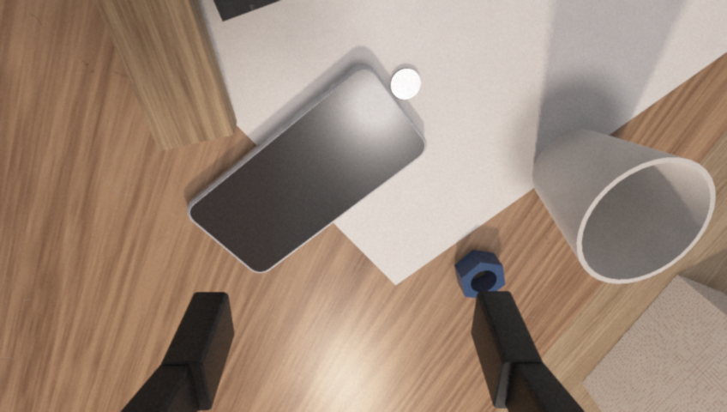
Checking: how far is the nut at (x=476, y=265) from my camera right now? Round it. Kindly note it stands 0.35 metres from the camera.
I'll go with the given 0.35 metres.

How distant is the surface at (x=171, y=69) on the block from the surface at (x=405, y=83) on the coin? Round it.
I get 0.13 metres.

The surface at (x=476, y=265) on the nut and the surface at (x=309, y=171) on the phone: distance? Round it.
0.14 metres

